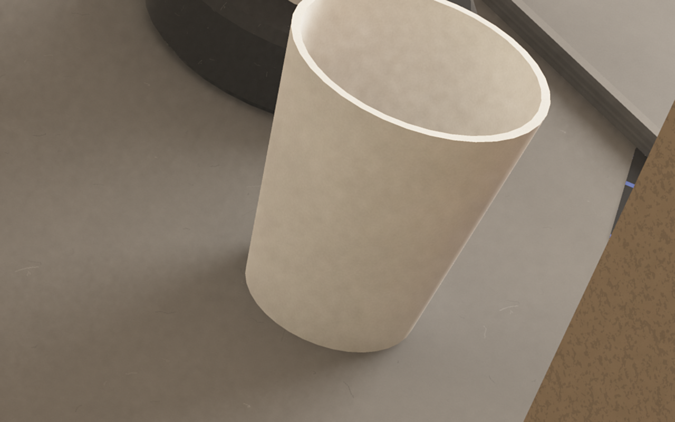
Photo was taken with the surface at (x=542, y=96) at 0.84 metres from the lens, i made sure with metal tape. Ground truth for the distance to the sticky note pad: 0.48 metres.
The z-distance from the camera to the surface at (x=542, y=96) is 0.84 metres.
